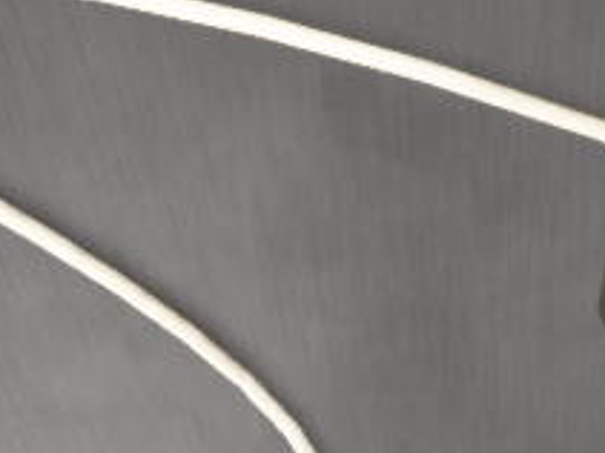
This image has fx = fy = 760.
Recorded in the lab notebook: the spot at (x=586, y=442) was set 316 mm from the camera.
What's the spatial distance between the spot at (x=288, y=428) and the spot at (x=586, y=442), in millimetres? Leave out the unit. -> 120
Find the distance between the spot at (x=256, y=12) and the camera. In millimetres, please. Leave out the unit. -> 207
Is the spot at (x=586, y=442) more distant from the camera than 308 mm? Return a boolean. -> True
